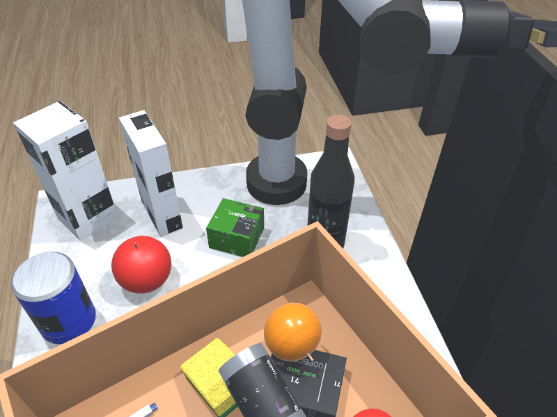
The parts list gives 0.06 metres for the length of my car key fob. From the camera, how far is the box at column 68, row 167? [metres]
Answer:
0.702 metres
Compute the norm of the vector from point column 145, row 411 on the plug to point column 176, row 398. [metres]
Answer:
0.038 metres
